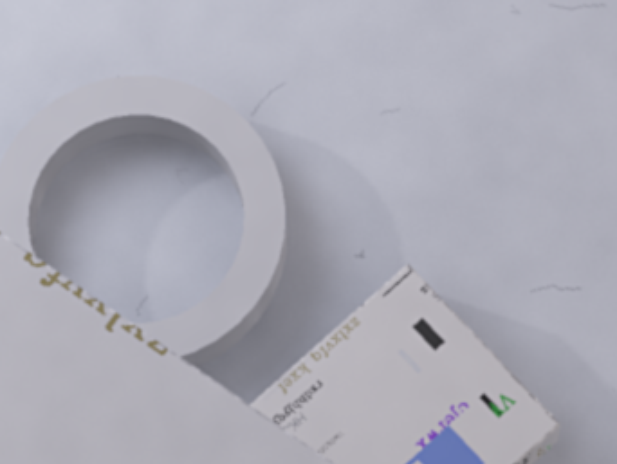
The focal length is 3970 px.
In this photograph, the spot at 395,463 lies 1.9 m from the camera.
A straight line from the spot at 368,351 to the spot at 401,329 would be 0.02 m long.
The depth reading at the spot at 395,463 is 1.9 m.
